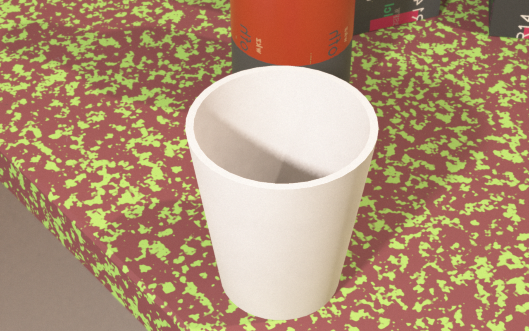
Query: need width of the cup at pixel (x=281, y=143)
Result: 6.6 centimetres
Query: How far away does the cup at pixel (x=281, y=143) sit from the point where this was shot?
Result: 45.2 centimetres
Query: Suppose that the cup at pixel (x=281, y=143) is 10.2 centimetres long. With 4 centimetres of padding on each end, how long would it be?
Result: 18.2 centimetres
